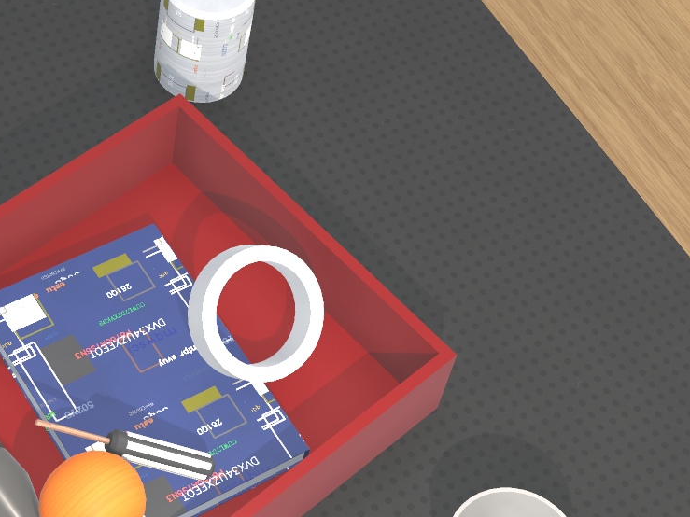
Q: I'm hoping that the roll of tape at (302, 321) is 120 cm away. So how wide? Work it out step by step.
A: Distance from the camera: about 138.2 cm
Opposite edges: (189, 305), (322, 320)
Span in the image = sqrt((322 - 189)^2 + (320 - 305)^2) = 134 px
Focal length: about 1930 px
Actual span = distance from the camera * span in the image / focal length = 138.2 * 134 / 1930 = 9.6 cm
